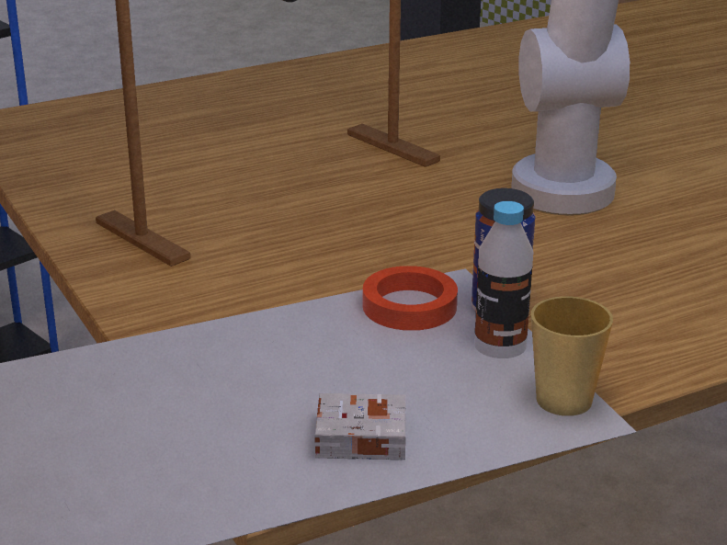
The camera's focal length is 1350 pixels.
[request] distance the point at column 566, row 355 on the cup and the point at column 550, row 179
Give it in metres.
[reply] 0.51 metres
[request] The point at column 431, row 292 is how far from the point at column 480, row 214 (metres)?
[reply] 0.13 metres
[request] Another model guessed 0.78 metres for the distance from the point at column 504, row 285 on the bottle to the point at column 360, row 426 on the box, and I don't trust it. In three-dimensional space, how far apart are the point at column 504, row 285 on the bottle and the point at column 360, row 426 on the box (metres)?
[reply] 0.23 metres
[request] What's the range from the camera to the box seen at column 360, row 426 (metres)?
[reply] 1.28 metres
